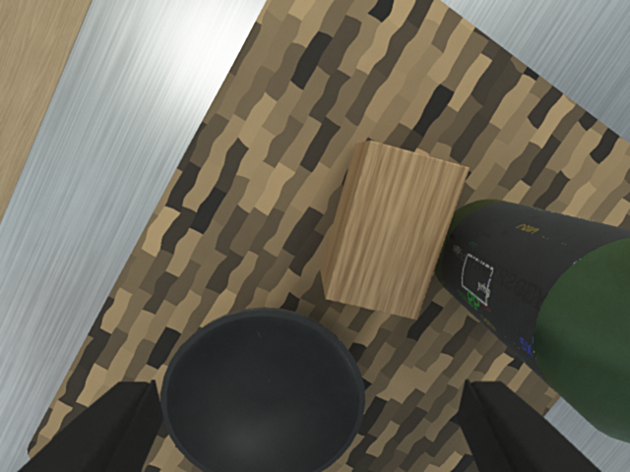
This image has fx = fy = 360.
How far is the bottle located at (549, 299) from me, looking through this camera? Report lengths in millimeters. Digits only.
113
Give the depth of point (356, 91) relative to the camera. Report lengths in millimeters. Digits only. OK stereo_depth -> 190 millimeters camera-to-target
190
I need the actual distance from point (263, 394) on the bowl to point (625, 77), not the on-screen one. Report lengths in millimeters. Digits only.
271
